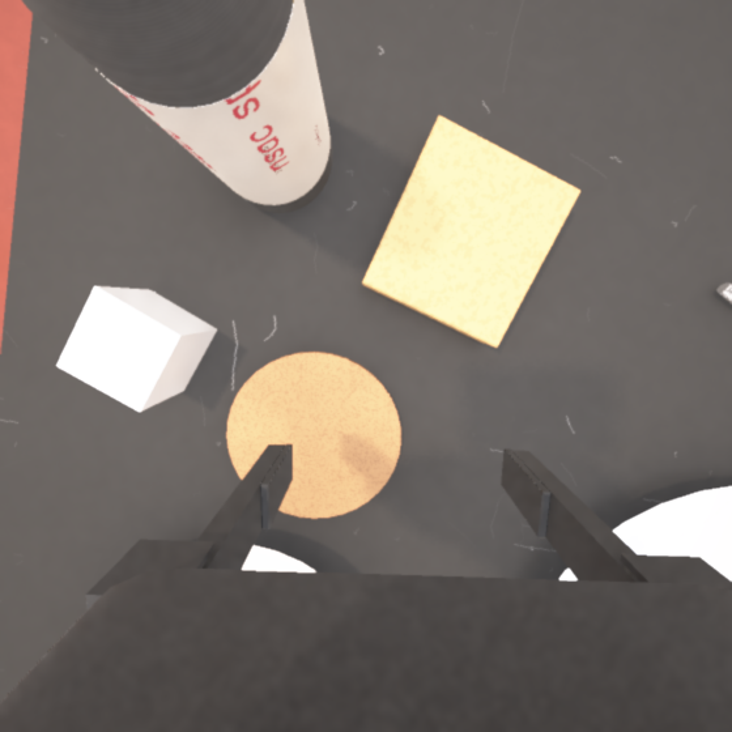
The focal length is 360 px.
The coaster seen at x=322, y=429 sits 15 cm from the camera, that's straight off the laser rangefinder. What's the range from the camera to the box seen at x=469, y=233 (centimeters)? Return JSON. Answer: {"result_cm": 12.5}
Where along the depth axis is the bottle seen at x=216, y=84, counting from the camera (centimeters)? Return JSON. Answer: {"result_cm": 6}
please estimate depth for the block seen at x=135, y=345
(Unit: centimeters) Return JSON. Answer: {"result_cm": 11.7}
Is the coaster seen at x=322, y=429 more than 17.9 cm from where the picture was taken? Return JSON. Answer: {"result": false}
